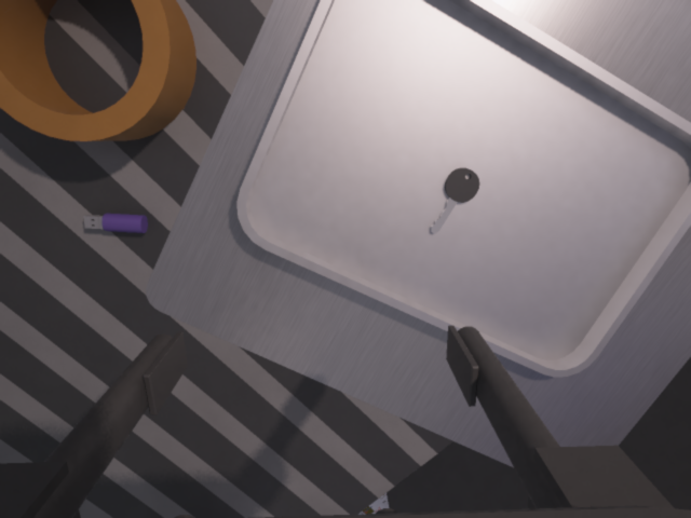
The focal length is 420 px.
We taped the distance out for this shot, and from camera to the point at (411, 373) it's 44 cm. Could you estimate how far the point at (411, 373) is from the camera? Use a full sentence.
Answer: The depth of the point at (411, 373) is 44 cm.
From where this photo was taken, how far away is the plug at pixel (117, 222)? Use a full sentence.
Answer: The z-distance from the camera to the plug at pixel (117, 222) is 36.6 cm.
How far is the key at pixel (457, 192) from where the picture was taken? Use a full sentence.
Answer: In camera coordinates, the key at pixel (457, 192) has a depth of 38.2 cm.
